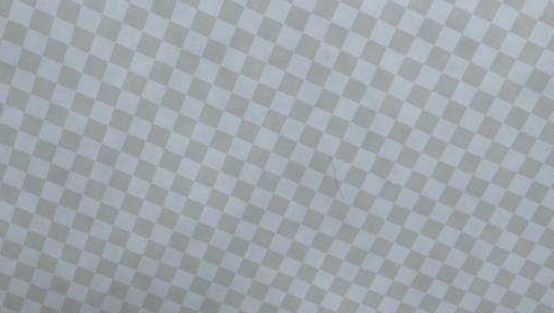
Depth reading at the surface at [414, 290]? 0.284 metres
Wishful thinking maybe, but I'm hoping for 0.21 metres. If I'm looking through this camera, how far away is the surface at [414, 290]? 0.284 metres
